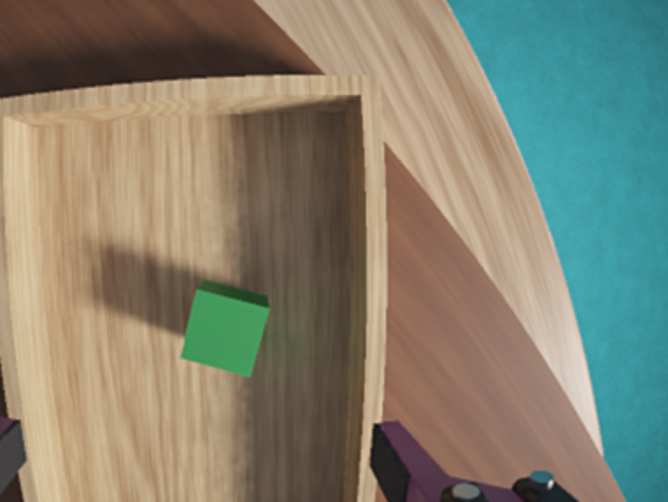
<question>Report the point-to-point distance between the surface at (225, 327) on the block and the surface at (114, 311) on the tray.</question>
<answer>5.5 cm.</answer>
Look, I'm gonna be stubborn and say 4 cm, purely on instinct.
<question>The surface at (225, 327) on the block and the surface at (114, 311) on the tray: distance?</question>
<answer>5.5 cm.</answer>
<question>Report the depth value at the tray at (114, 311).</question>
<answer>19.2 cm.</answer>
